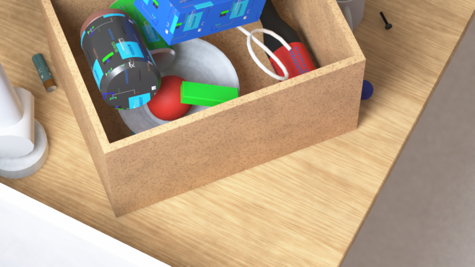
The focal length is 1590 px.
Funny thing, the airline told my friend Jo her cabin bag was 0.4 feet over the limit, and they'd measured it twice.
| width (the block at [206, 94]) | 0.1 feet |
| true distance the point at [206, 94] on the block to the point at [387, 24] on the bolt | 1.2 feet |
